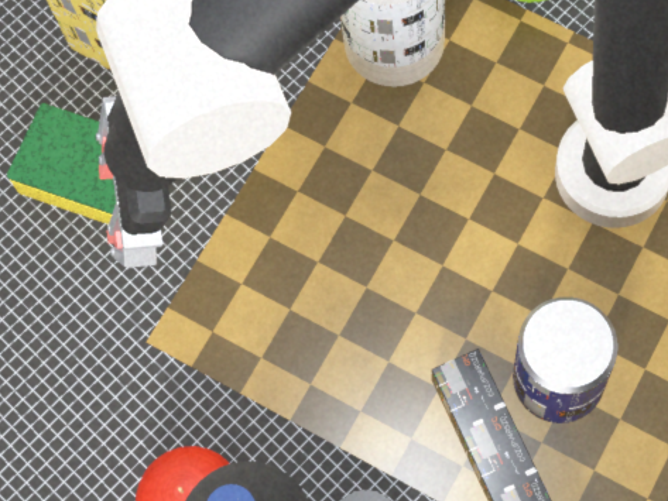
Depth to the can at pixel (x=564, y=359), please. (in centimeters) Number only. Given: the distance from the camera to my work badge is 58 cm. 118.7
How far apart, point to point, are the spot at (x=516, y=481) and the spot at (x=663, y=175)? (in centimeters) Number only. 28
